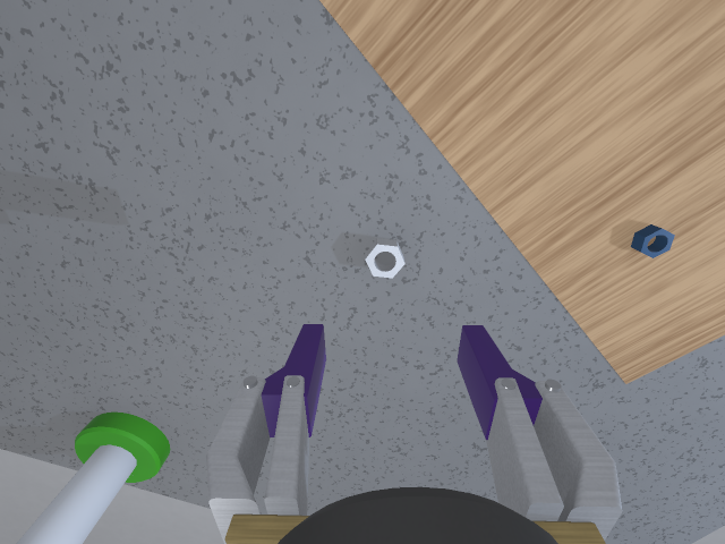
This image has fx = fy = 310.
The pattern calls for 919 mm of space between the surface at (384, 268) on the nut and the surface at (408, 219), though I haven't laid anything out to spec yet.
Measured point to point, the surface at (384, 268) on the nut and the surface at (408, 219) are 41 mm apart.
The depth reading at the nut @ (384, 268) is 240 mm.
